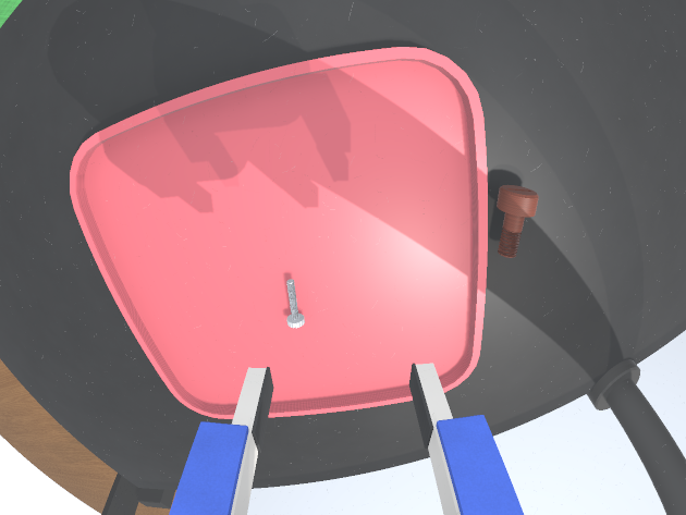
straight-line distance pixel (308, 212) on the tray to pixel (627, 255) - 32.6 cm
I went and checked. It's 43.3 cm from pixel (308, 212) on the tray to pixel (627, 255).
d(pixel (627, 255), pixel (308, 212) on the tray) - 43.3 cm
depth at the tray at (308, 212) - 30.8 cm
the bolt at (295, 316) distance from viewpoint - 34.6 cm
